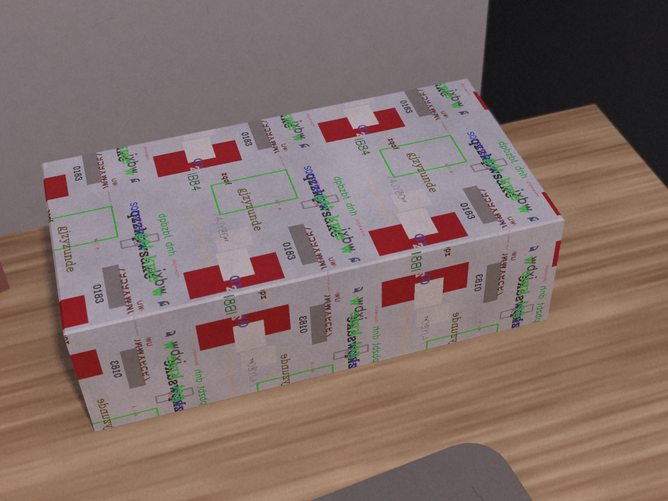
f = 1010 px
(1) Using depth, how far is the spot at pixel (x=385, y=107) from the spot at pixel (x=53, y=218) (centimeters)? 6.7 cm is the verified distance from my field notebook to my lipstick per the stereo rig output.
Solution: Approximately 14 cm.
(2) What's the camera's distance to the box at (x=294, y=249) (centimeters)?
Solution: Approximately 36 cm.
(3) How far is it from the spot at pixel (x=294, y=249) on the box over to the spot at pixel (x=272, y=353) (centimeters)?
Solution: Approximately 4 cm.
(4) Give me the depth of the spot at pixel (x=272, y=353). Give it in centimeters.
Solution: Approximately 37 cm.
